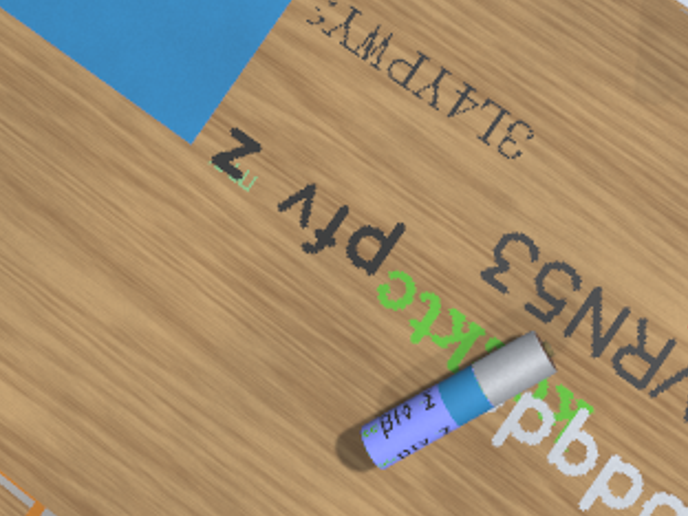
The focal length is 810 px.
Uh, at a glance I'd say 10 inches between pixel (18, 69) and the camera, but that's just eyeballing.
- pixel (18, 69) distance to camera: 8.3 inches
